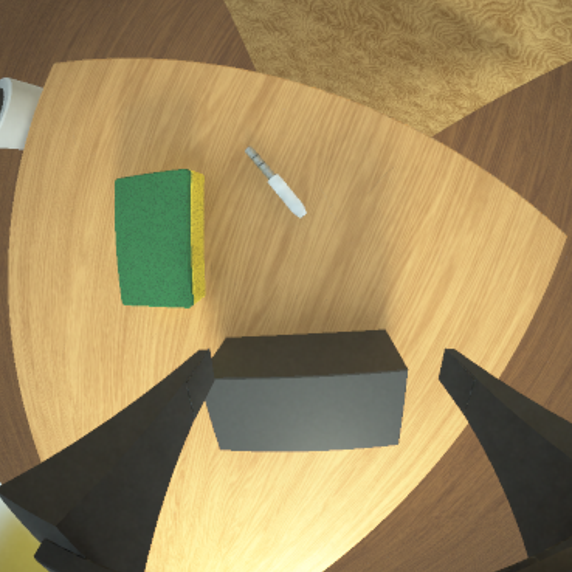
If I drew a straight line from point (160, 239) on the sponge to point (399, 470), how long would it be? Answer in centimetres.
32.3
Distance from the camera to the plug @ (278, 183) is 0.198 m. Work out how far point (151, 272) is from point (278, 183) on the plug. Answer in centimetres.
10.9
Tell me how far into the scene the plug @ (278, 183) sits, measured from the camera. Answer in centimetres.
19.8
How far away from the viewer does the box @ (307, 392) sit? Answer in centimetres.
16.9
